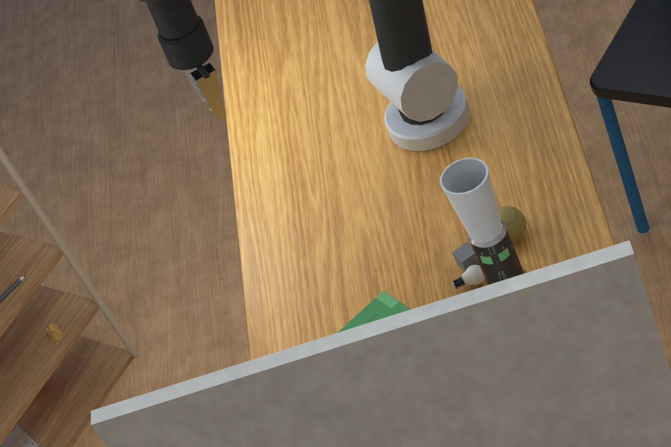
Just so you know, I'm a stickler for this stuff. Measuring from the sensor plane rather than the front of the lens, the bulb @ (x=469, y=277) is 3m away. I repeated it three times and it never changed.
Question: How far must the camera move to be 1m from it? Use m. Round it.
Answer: 2m

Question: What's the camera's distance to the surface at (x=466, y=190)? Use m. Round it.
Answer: 2.6m

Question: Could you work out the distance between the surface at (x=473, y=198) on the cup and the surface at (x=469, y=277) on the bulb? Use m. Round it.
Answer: 0.5m

